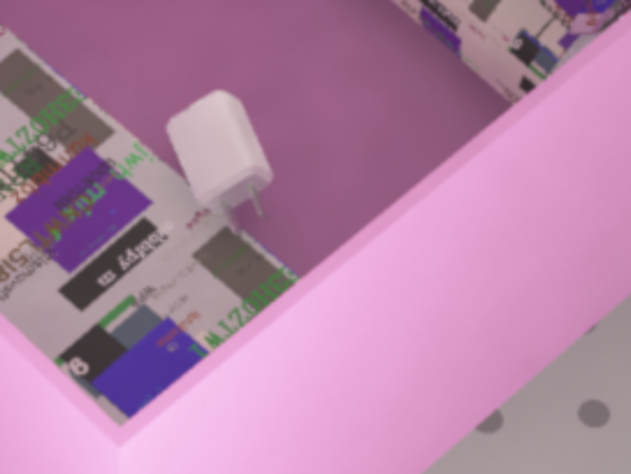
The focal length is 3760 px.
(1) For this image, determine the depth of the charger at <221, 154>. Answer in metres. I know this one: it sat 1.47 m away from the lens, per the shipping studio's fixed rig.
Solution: 1.47 m.
